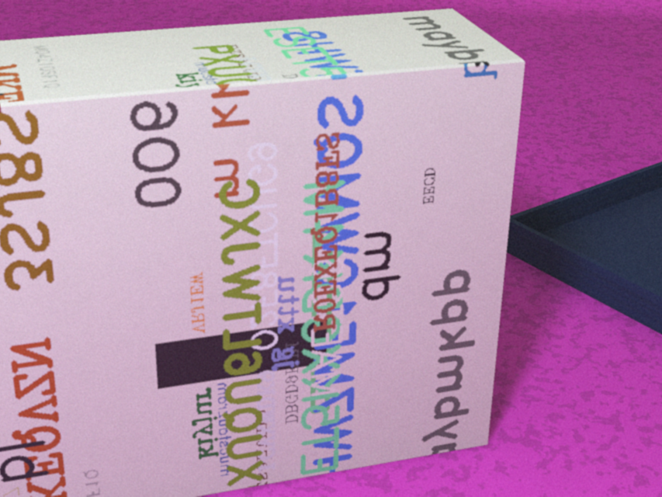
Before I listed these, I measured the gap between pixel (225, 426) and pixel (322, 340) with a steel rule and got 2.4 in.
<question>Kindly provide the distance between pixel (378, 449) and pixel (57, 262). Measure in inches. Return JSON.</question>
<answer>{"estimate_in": 7.5}</answer>
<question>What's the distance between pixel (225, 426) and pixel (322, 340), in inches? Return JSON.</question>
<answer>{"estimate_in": 2.4}</answer>
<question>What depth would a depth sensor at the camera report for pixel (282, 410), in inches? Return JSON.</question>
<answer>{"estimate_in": 21.8}</answer>
